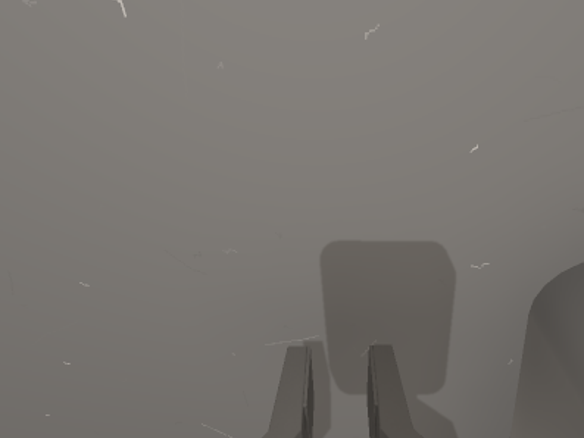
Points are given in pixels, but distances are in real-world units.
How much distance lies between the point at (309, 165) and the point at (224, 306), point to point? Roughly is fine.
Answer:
About 2 inches
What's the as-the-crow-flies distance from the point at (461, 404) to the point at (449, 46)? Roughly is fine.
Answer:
About 5 inches
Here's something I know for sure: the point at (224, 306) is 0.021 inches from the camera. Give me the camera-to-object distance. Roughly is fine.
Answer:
0.021 inches can't be right. It looks like about 5 inches.
